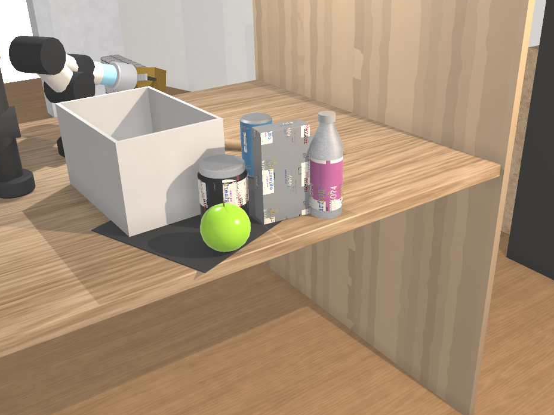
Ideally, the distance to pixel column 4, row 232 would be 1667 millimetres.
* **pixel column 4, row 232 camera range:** 1084 millimetres
